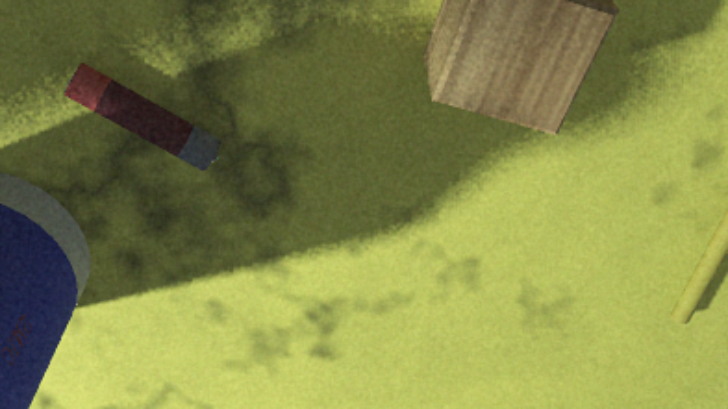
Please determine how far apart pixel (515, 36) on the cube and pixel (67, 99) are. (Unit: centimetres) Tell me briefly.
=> Around 13 cm.
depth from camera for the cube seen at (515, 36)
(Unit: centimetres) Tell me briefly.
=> 18 cm or so.
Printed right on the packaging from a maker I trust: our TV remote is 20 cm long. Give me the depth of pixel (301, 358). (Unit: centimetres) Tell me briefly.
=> Around 28 cm.
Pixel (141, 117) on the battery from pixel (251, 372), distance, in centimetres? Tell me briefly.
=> That's roughly 11 cm.
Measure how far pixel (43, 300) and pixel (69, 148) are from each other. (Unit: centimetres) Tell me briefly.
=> Close to 5 cm.
